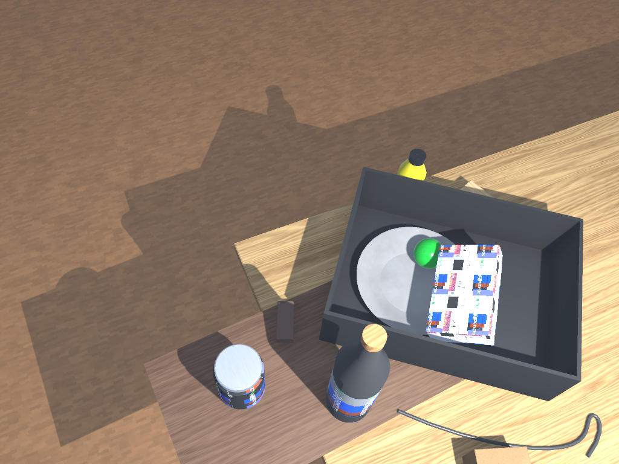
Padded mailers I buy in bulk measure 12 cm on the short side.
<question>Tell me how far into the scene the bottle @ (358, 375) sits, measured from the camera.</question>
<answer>Approx. 74 cm</answer>
